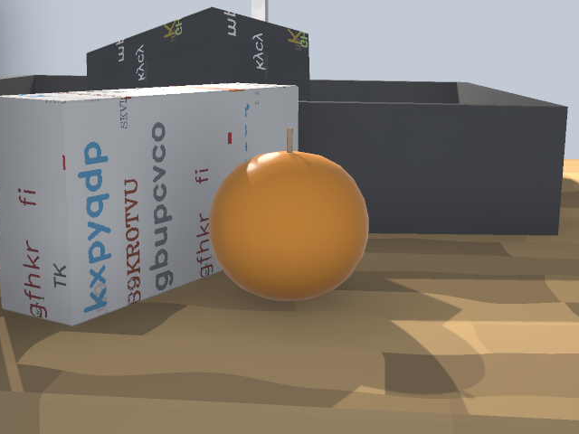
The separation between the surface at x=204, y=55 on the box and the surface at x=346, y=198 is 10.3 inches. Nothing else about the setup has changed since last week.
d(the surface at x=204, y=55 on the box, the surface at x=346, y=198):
10.3 inches
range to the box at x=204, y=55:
22.2 inches
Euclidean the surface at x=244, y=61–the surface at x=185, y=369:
13.2 inches
